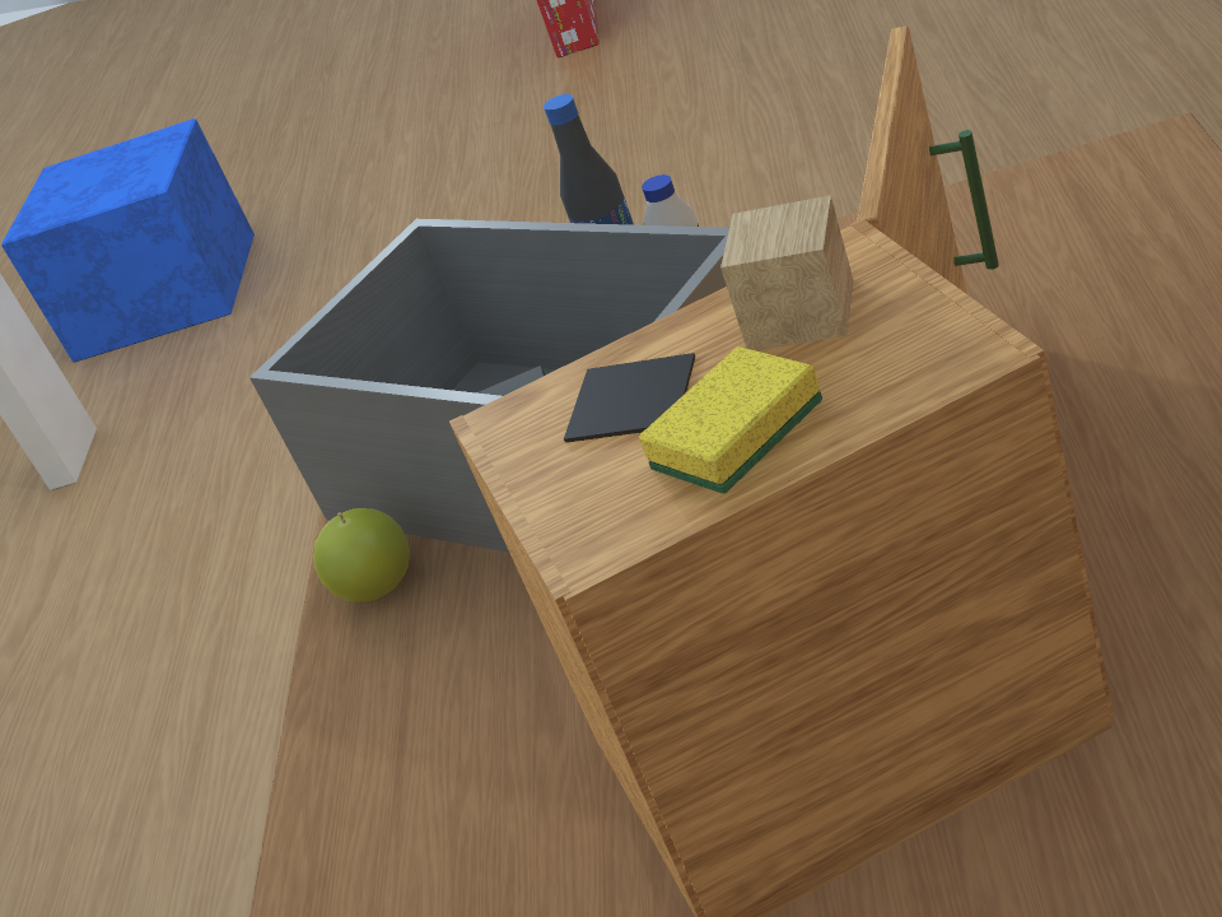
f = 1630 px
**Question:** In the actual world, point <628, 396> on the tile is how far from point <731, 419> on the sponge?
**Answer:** 10.8 cm

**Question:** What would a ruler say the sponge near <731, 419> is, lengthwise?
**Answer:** 9.6 cm

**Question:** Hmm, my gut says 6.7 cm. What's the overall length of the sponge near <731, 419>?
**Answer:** 9.6 cm

